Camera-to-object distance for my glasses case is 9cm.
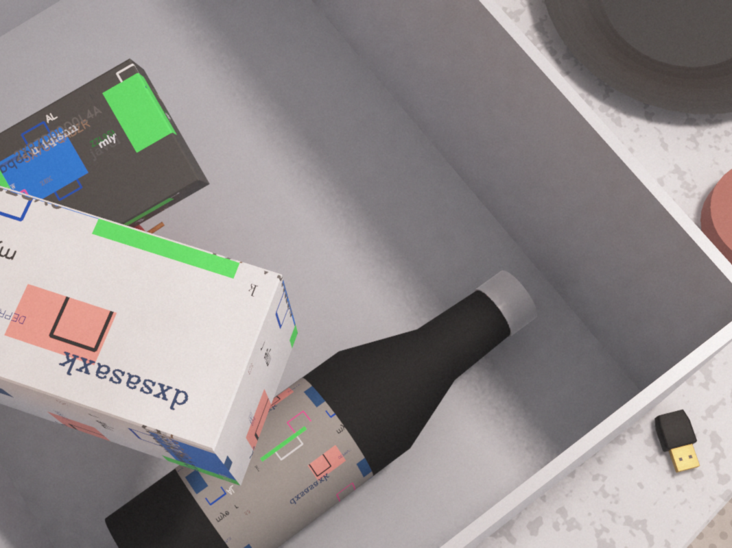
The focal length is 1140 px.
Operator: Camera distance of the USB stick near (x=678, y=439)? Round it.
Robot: 59cm.
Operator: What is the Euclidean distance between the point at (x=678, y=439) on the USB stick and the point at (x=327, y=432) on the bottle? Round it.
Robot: 19cm.
